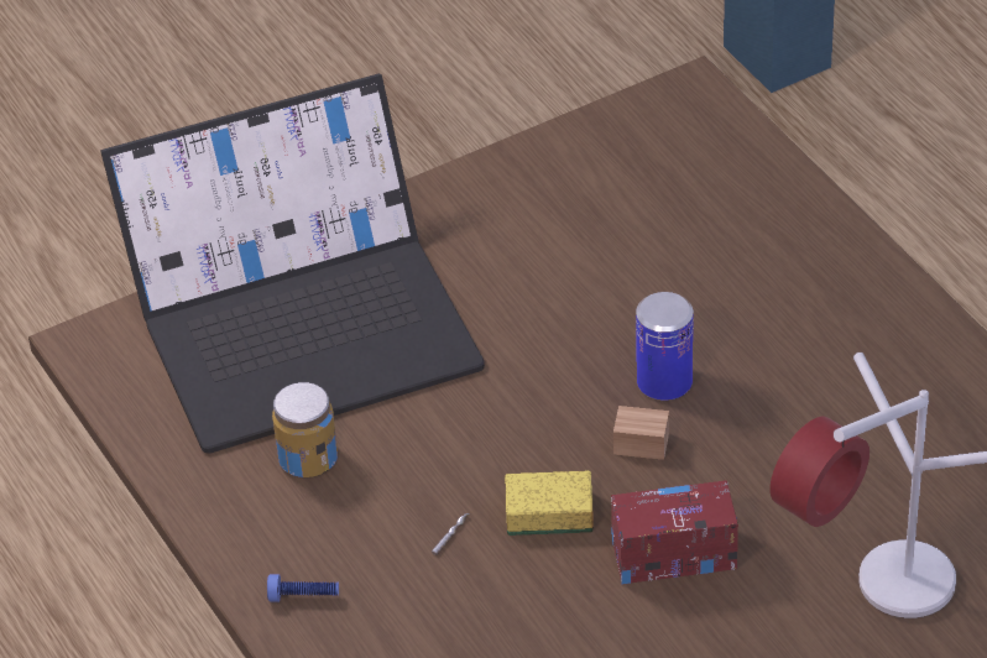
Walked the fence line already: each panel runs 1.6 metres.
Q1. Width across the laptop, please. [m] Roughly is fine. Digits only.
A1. 0.4

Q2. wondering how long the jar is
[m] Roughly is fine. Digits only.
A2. 0.1

